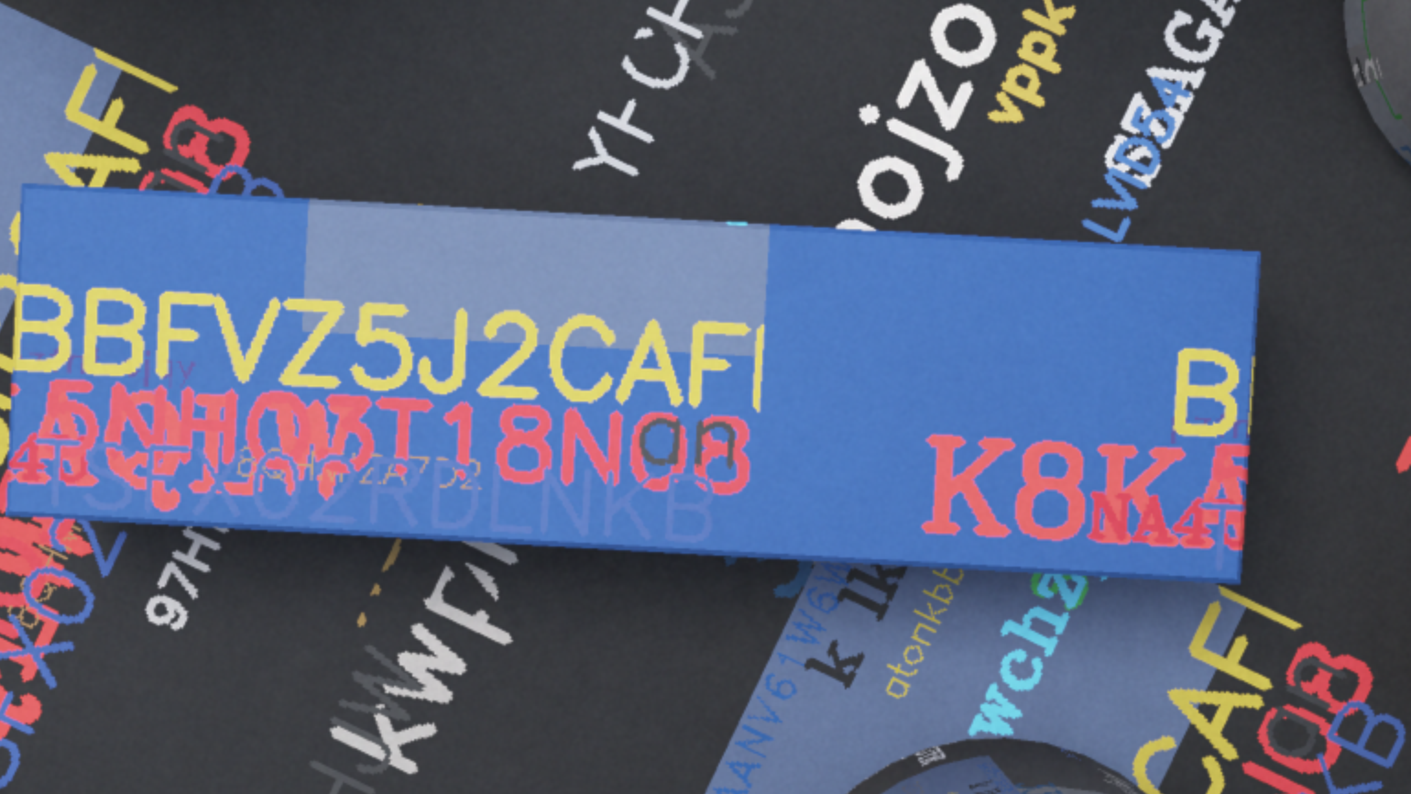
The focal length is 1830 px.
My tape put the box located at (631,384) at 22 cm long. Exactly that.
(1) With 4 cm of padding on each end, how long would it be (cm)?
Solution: 30 cm.
